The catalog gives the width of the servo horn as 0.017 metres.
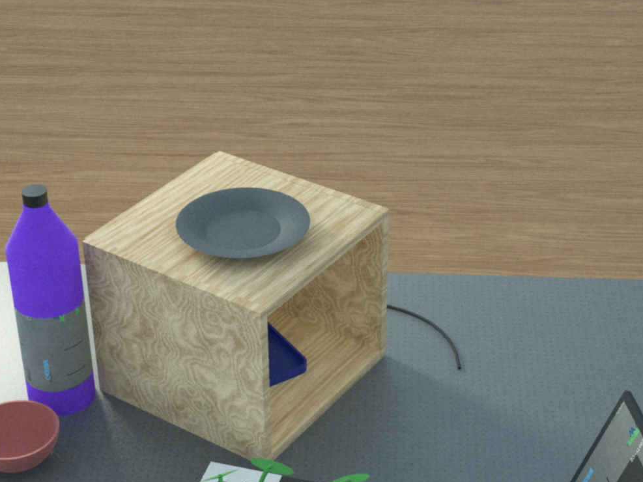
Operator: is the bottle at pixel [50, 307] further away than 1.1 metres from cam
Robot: Yes
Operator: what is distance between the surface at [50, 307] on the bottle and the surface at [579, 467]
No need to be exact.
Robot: 0.7 metres
